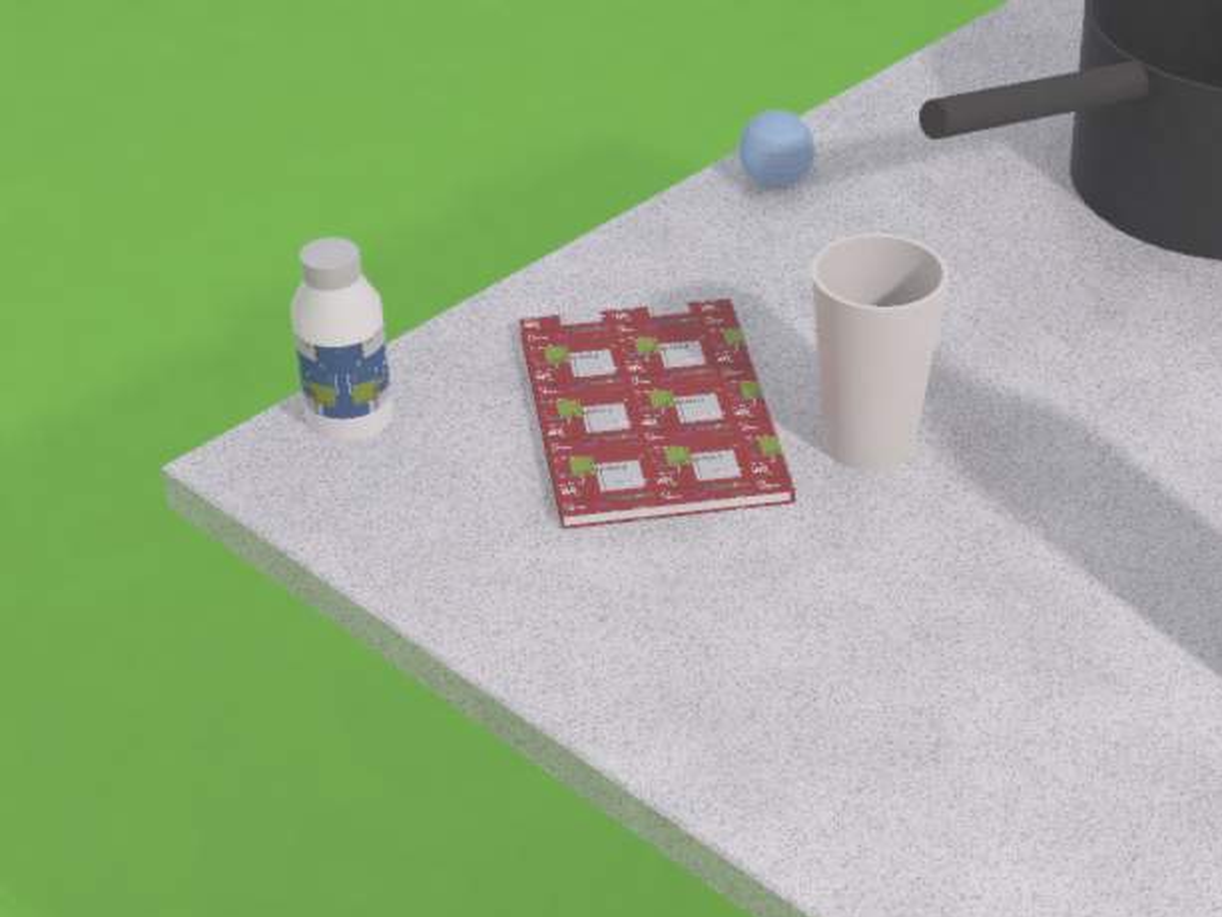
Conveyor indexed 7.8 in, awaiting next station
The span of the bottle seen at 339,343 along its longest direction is 4.4 in.
